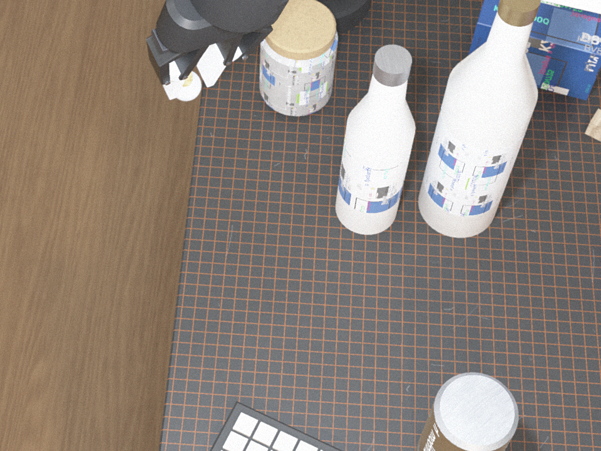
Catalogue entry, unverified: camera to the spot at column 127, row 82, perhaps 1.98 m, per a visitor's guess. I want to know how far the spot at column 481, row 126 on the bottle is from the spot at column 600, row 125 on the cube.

0.257 m

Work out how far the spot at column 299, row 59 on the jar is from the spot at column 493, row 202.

Somewhere around 0.227 m.

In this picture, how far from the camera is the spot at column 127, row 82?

Maybe 2.354 m.

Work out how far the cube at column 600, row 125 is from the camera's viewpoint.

Maybe 1.178 m.

